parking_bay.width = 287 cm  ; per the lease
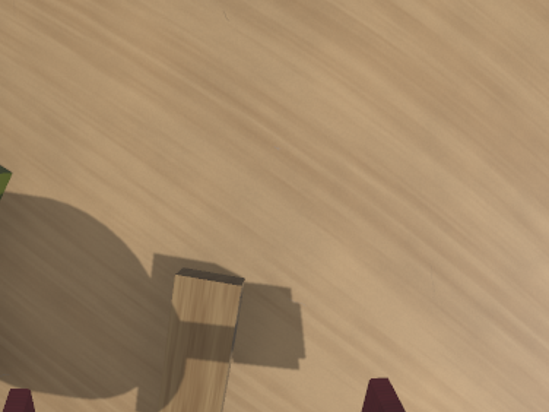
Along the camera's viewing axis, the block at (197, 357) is 20 cm out.
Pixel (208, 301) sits 19 cm from the camera.
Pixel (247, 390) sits 21 cm from the camera.
